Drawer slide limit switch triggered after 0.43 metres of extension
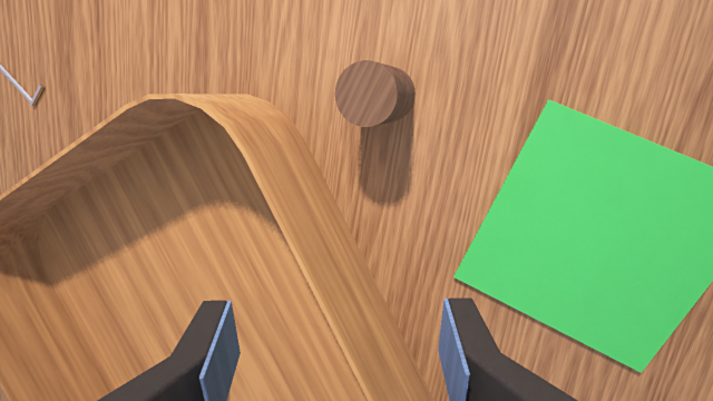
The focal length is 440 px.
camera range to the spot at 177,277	0.282 metres.
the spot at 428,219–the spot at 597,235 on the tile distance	0.077 metres.
